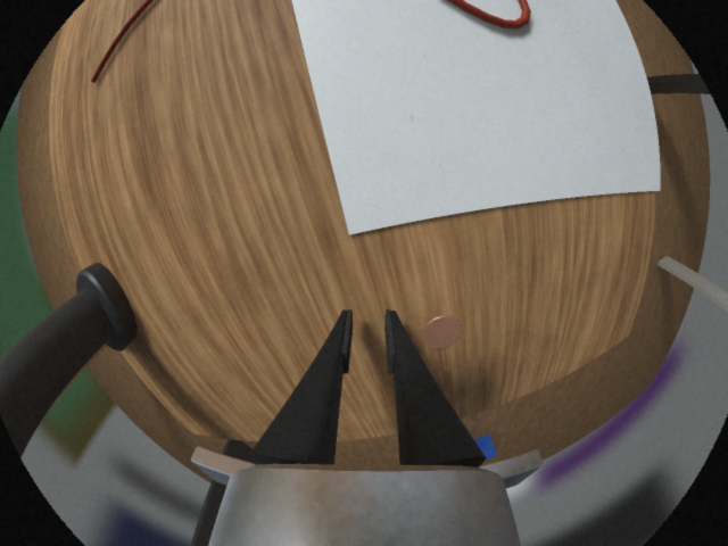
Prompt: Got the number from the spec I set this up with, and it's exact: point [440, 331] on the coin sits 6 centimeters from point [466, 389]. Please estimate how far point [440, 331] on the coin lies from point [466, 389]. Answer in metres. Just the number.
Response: 0.06

